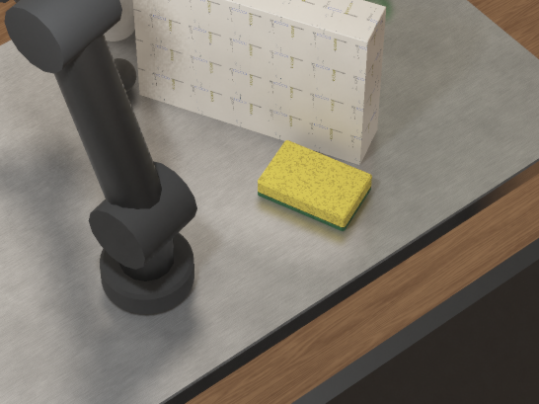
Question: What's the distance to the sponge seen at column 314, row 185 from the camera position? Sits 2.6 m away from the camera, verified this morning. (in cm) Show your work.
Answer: Depth ~ 260.0 cm (your figure)
Answer: 260.0 cm
